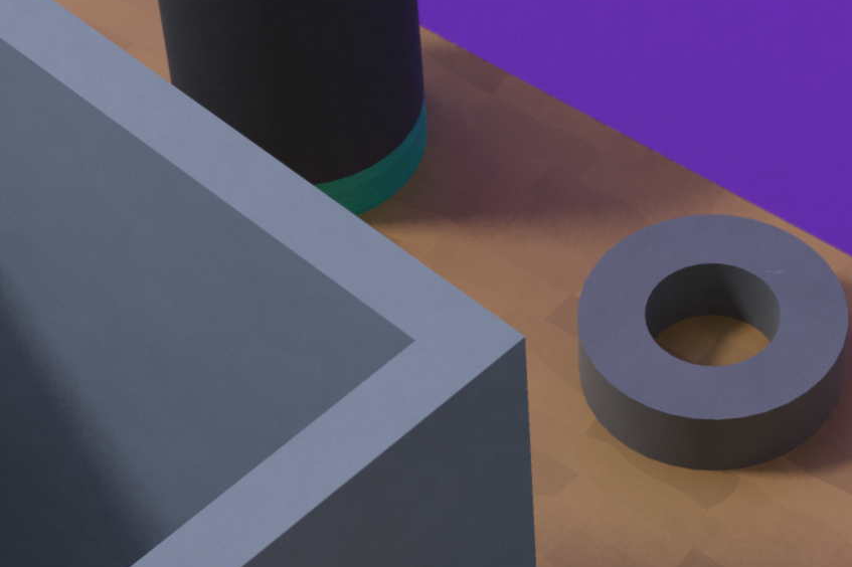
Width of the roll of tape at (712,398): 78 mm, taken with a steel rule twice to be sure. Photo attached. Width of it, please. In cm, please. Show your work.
Actual size = 7.8 cm (from the question)
There's nothing to calculate: the width is 7.8 cm.
